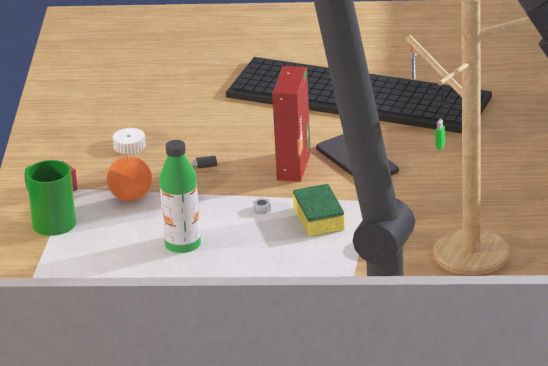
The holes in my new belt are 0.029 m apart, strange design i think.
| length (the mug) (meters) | 0.12 |
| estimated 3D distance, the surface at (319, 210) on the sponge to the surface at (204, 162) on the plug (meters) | 0.27 |
